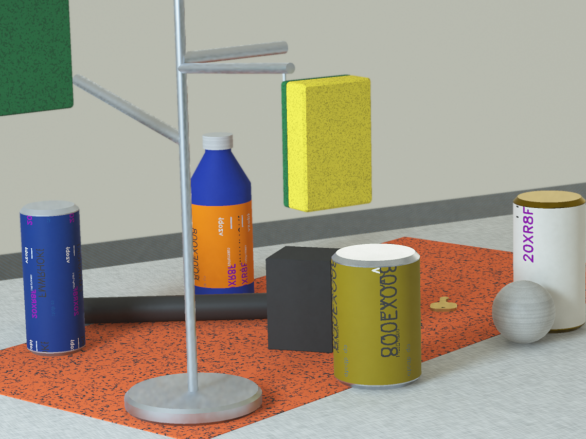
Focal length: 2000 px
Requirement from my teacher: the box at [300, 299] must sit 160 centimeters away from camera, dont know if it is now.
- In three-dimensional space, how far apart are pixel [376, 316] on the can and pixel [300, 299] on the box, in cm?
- 15 centimeters
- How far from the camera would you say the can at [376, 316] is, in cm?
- 164 centimeters
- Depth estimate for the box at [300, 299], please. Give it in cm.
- 178 centimeters
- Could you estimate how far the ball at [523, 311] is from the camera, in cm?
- 177 centimeters
